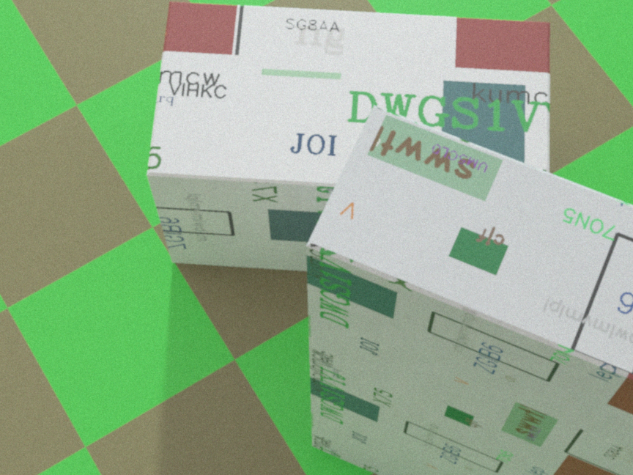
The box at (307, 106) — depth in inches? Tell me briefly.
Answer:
15.6 in from the camera.
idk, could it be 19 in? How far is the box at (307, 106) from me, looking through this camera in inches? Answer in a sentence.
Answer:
The camera is 15.6 in from the box at (307, 106).
